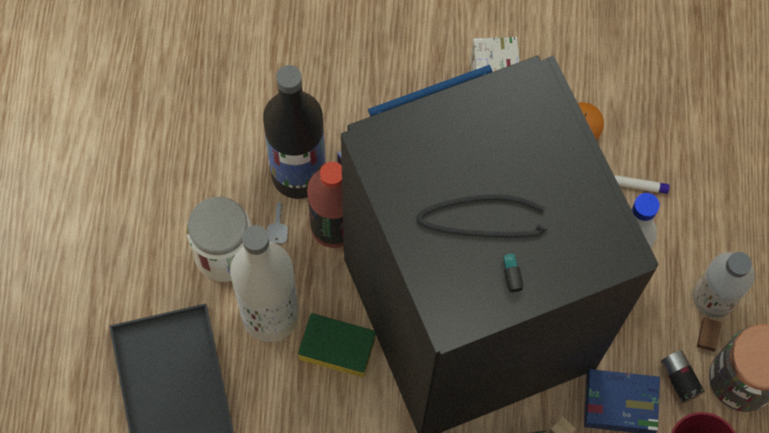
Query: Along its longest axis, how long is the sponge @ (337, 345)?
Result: about 0.09 m
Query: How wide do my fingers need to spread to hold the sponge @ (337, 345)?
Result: about 0.06 m
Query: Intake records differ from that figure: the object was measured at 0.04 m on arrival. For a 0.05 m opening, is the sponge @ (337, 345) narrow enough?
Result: yes
